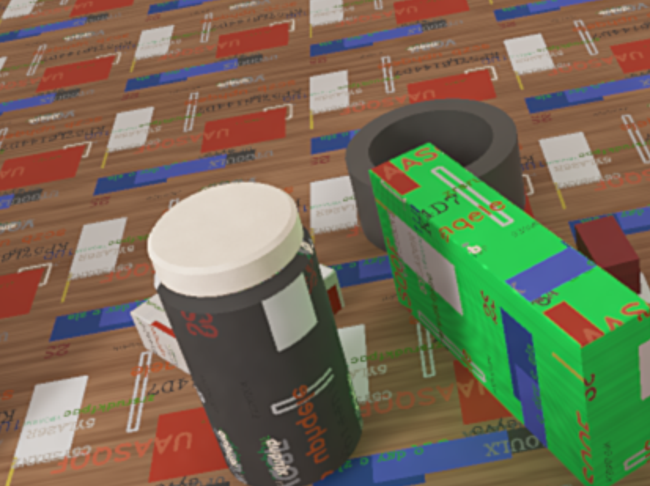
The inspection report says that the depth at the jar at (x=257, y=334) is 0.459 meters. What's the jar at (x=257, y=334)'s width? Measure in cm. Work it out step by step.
Distance from the camera ≈ 45.9 cm (from the question)
Edges: (187, 365), (331, 307)
Span in the image = √((331 - 187)² + (365 - 307)²) = 155 px
Focal length ≈ 1060 px
Actual span = distance from the camera · span in the image / focal length = 45.9 · 155 / 1060 = 6.7 cm
